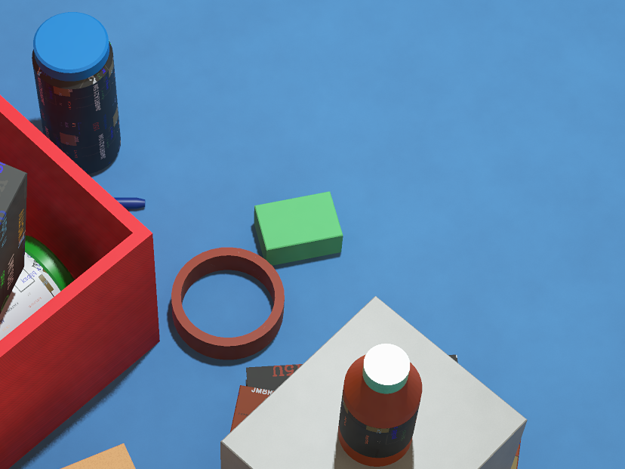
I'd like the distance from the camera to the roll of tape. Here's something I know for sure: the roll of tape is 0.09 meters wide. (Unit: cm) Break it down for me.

Physical size = 9.0 cm (as stated)
Opposite edges: (171, 303), (284, 303)
Size in the image = 284 − 171 = 113 px
Focal length ≈ 1830 px
Distance from the camera = focal length × physical size ÷ size in the image = 1830 × 9.0 ÷ 113 = 145.8 cm
